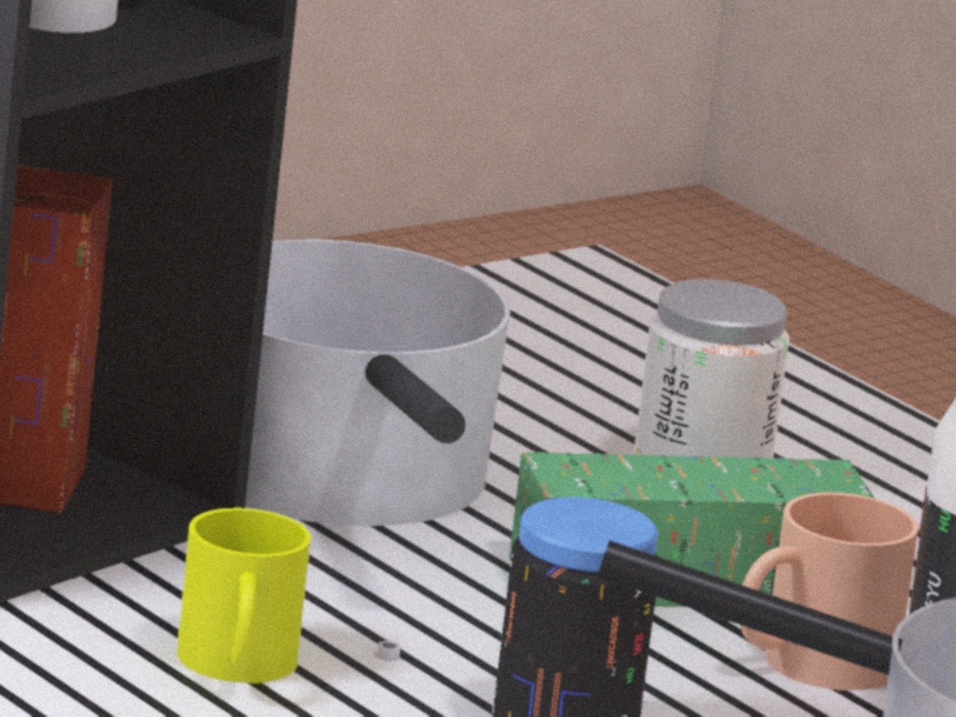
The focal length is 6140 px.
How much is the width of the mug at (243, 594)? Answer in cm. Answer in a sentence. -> I'd put it at 7 cm.
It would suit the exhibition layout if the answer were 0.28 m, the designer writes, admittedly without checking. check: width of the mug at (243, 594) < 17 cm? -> Yes
